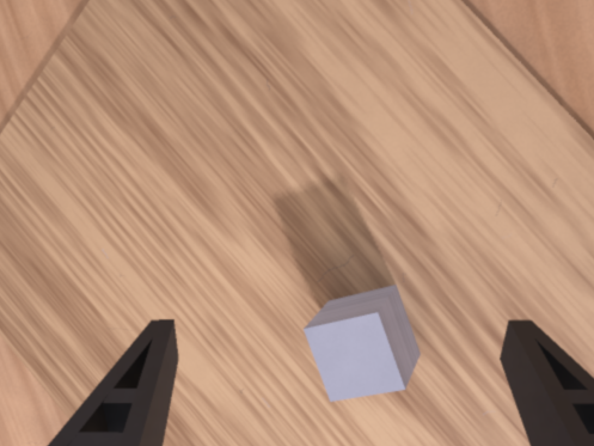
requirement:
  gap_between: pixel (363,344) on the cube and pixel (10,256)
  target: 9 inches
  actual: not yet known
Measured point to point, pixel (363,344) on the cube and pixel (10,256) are 6 inches apart.
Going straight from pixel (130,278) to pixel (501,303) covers 5 inches.
